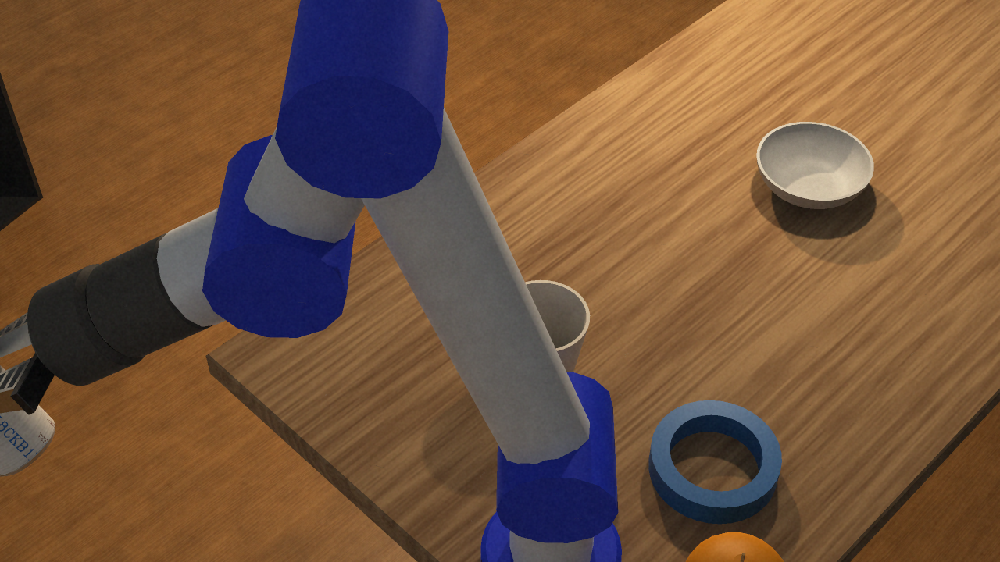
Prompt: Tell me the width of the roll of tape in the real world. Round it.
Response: Roughly 11 cm.

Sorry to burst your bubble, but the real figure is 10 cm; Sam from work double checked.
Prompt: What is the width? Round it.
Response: 10 cm.

